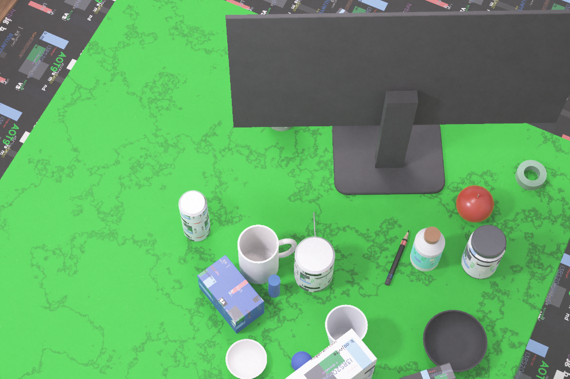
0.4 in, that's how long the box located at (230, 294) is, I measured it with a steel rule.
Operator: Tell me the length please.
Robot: 0.4 in can't be right. It looks like about 0.4 feet.
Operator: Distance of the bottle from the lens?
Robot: 6.9 feet
